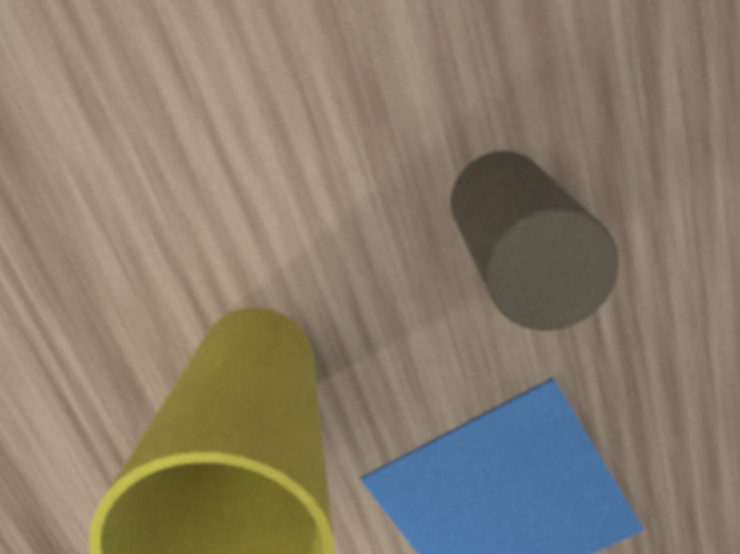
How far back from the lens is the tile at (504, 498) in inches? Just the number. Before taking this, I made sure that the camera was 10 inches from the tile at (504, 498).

10

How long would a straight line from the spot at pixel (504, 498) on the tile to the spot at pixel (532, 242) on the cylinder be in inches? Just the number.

5.2

